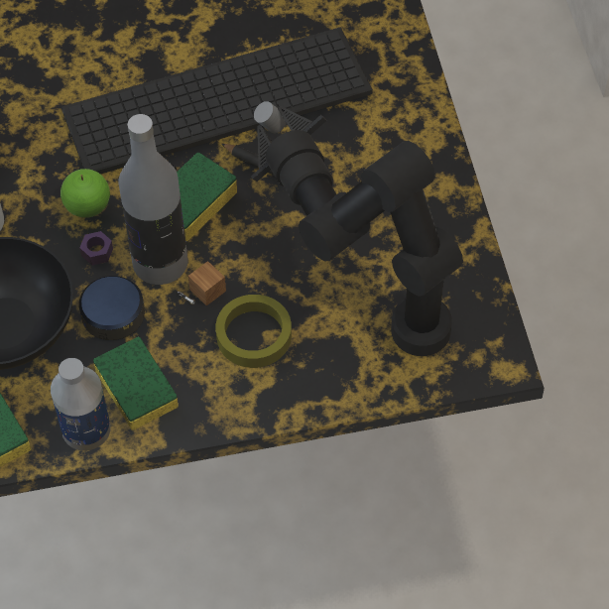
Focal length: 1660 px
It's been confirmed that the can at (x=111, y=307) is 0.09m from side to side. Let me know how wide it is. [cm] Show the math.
Actual size: about 9.0 cm (from the question)
Answer: 9.0 cm
